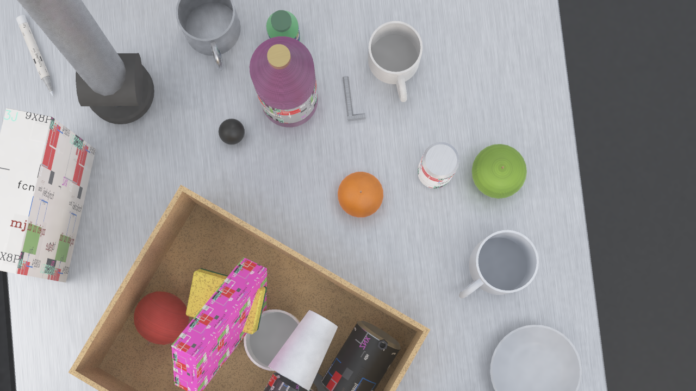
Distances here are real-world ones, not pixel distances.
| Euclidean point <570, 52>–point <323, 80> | 1.02 metres |
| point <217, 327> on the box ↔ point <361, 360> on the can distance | 0.24 metres |
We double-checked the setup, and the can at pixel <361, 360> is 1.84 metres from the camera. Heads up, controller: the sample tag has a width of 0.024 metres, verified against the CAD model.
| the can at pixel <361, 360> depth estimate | 1.84 metres |
